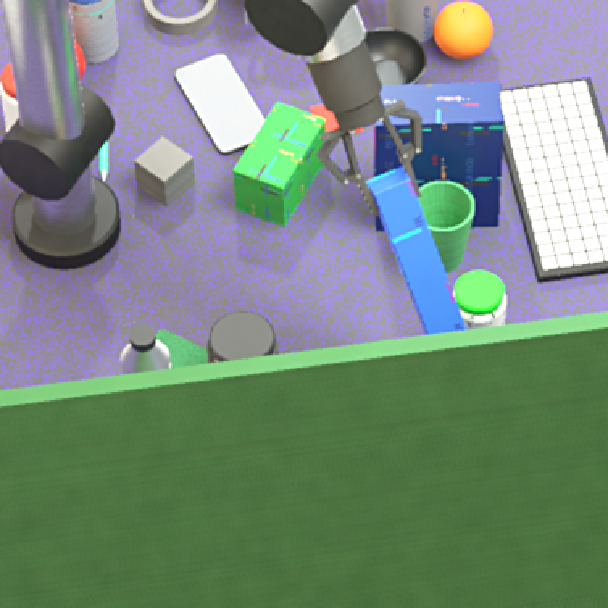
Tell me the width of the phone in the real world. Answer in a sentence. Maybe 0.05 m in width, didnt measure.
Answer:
The span of the phone from edge to edge is 0.07 m.
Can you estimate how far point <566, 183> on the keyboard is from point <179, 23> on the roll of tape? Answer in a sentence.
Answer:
As the crow flies, point <179, 23> on the roll of tape to point <566, 183> on the keyboard is 0.55 m.
